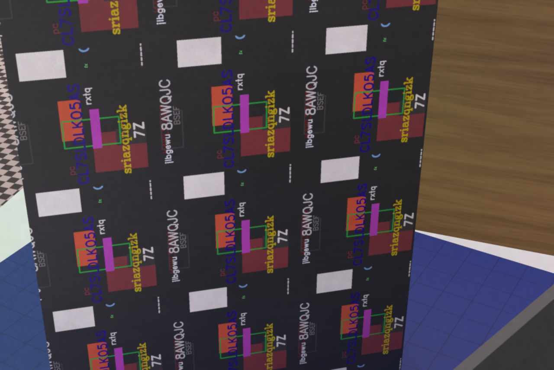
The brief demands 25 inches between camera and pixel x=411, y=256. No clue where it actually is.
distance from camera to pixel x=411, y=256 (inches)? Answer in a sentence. The camera is 19.9 inches from pixel x=411, y=256.
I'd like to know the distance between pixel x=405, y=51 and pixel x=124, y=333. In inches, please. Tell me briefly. About 8.1 inches.
